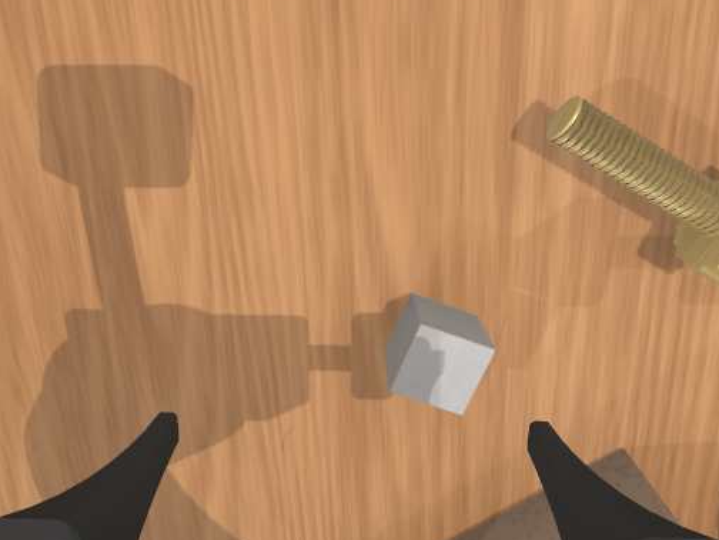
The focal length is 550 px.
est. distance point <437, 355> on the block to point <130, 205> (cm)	12
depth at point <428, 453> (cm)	24
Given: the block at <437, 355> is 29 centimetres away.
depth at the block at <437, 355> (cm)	29
